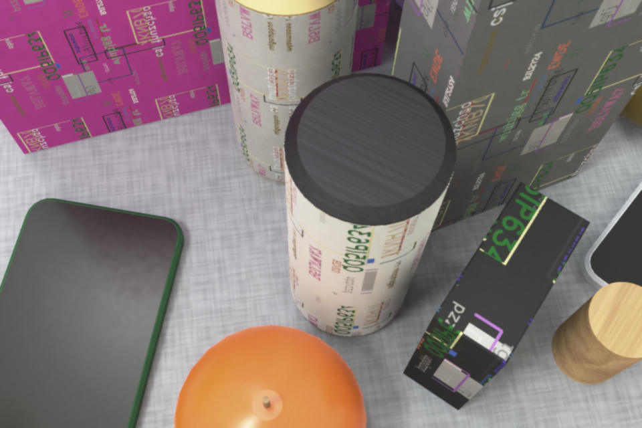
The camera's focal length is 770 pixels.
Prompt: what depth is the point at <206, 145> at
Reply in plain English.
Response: The camera is 15.1 in from the point at <206, 145>.

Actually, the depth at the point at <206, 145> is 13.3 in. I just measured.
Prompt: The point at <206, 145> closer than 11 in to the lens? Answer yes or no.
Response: no

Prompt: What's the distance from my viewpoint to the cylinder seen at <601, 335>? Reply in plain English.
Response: 10.3 in.

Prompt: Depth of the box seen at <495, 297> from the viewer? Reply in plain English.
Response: It's 9.1 in away.

